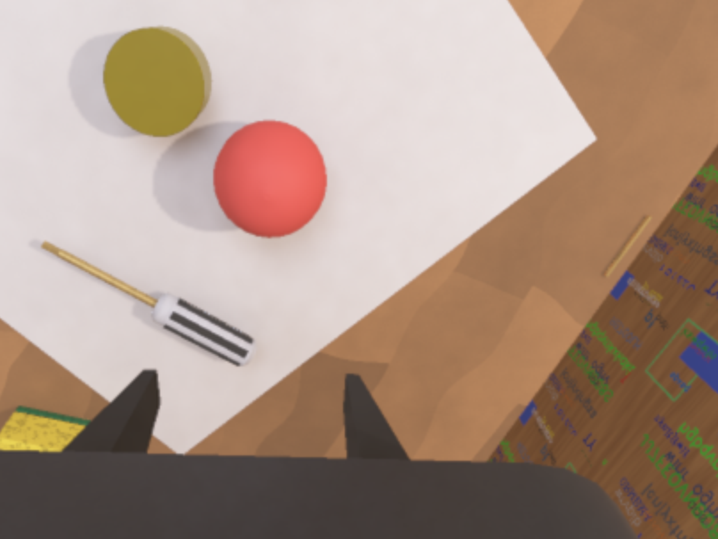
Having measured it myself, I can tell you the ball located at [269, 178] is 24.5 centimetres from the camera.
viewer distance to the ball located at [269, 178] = 24.5 centimetres.
